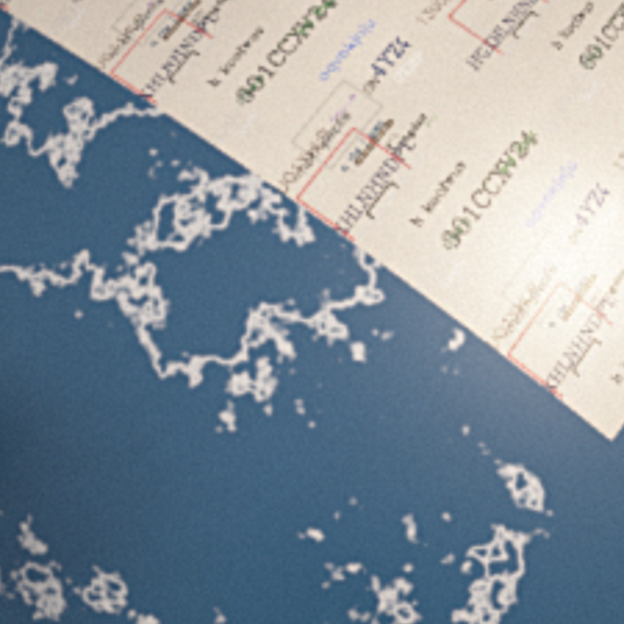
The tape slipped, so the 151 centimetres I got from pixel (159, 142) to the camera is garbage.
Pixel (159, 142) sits 17 centimetres from the camera.
